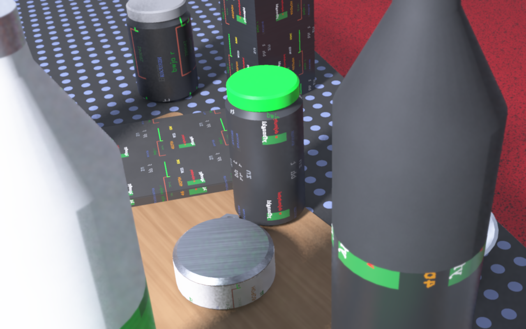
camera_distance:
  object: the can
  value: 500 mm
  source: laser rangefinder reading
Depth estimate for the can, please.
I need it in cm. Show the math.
Depth = 50.0 cm, as given
No estimate is needed, so the answer is 50.0 cm.
